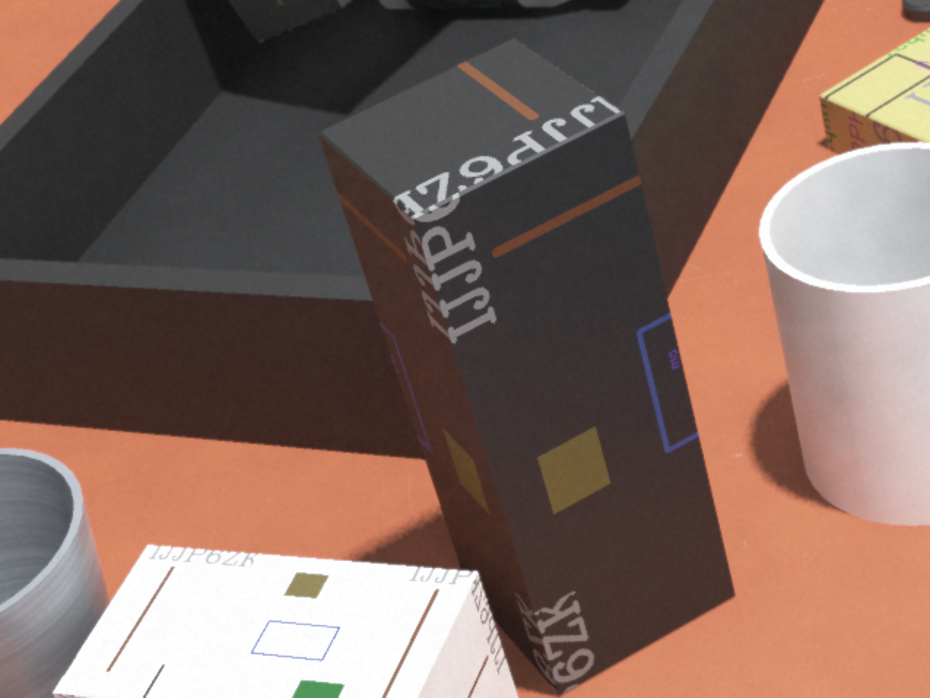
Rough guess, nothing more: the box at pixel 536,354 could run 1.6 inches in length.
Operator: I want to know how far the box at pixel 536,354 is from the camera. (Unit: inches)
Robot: ~24.5 inches
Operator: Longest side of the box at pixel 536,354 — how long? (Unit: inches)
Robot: ~7.8 inches
